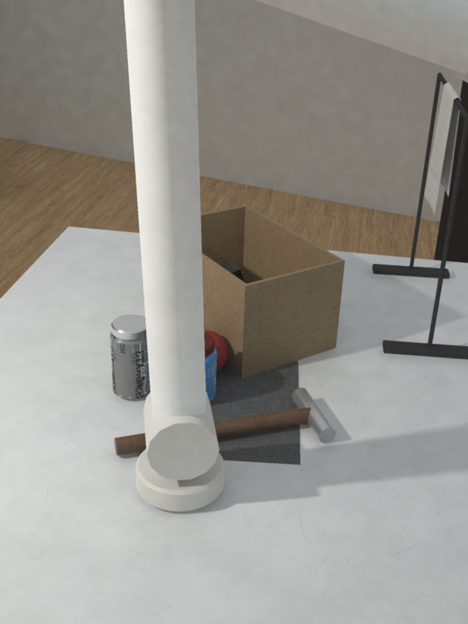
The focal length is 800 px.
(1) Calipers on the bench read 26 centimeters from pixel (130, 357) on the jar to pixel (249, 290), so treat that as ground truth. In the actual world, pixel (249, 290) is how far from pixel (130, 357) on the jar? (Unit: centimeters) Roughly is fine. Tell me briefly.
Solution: 26 centimeters
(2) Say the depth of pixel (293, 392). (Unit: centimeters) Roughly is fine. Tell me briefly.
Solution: 153 centimeters from the camera.
